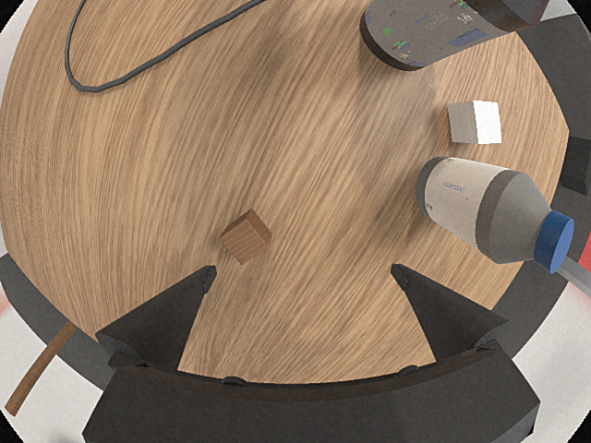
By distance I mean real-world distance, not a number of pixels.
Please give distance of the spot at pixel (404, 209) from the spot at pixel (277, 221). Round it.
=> 11 cm.
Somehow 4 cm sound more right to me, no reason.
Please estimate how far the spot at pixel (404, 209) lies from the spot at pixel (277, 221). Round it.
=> 11 cm.
